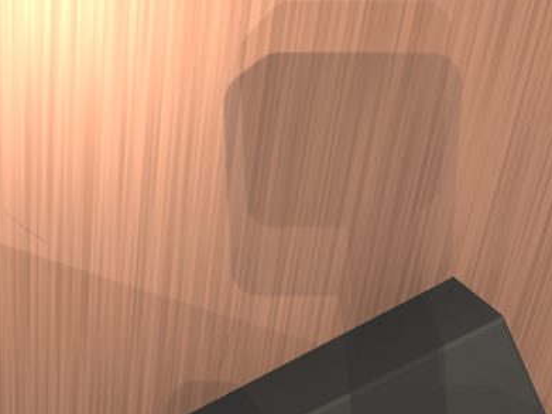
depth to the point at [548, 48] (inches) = 5.2
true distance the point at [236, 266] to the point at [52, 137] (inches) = 1.9
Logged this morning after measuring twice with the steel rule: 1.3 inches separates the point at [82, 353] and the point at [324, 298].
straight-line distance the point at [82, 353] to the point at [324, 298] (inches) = 1.3
